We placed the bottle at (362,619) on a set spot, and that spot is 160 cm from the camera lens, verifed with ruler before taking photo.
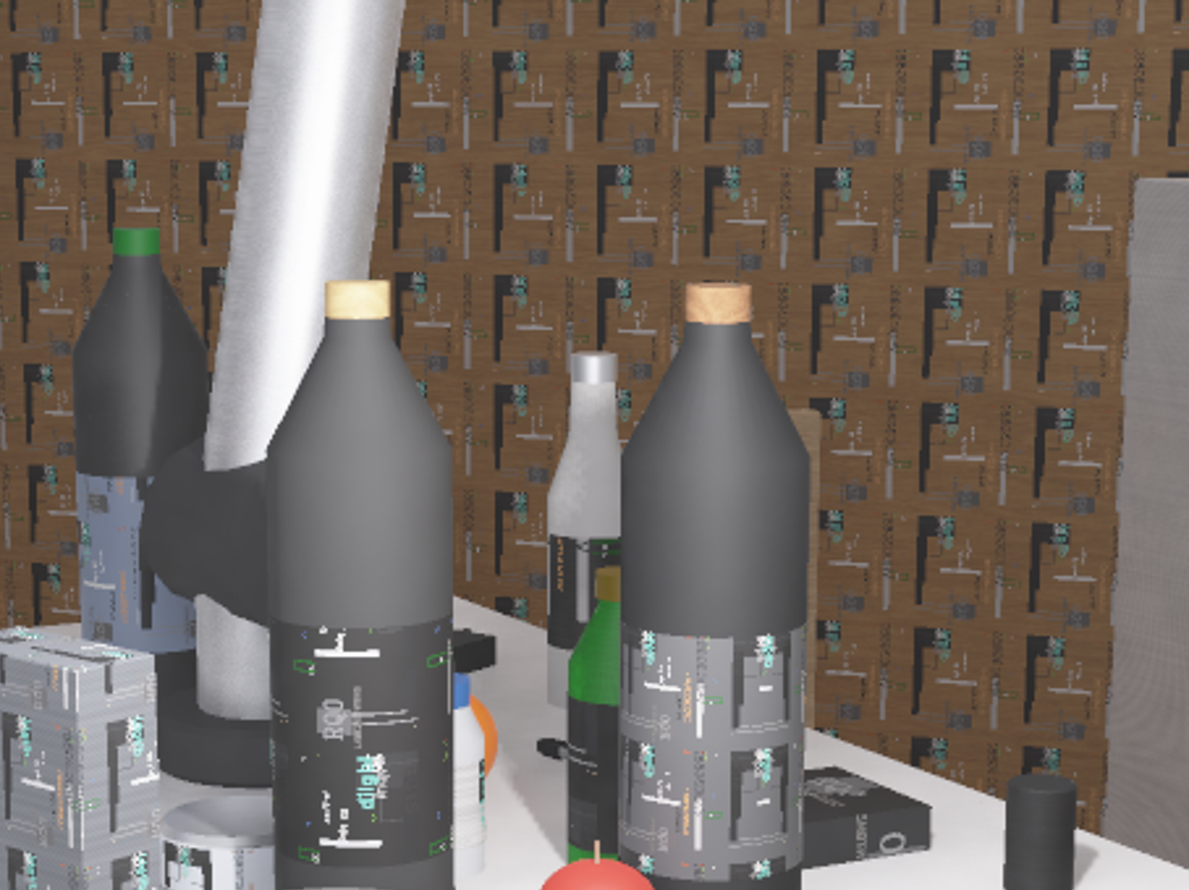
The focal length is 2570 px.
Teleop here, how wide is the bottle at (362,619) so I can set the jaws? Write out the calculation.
Depth = 160.0 cm (your figure)
Opposite edges: (272, 604), (452, 602)
Size in the image = √((452 - 272)² + (604 - 602)²) = 180 px
Physical size = depth × size in the image / focal length = 160.0 × 180 / 2570 = 11.2 cm
